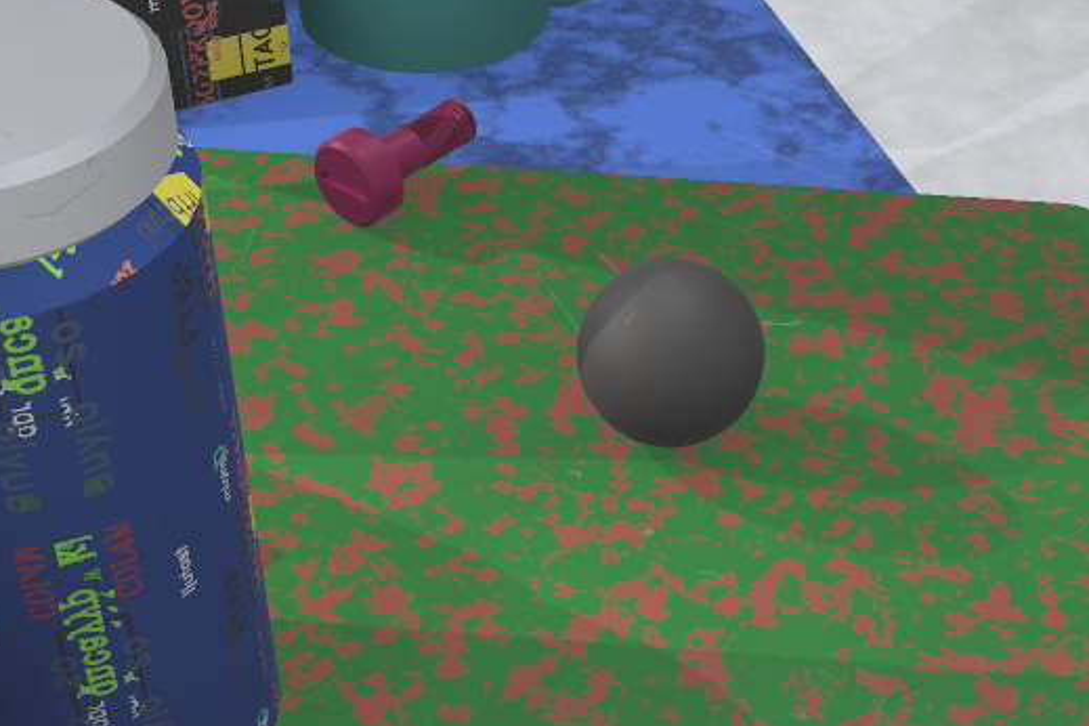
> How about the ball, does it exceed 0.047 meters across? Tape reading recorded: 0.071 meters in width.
yes
